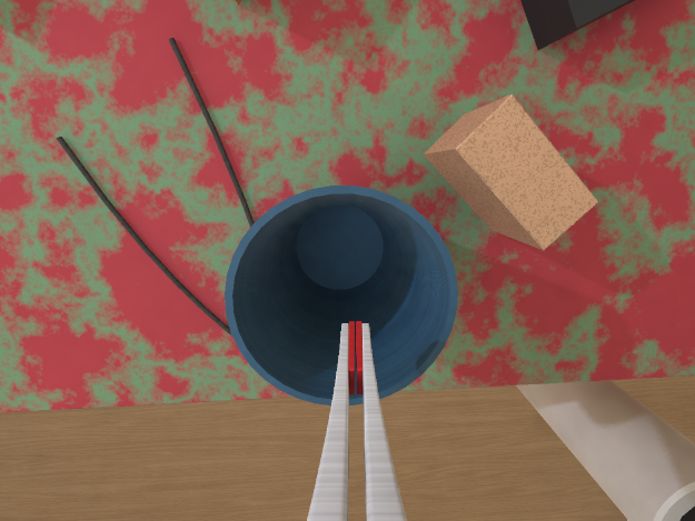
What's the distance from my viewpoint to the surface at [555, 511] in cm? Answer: Roughly 147.8 cm.
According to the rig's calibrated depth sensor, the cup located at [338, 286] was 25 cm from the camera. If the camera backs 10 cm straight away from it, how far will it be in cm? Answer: 35 cm.
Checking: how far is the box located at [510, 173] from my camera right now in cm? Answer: Roughly 17.3 cm.
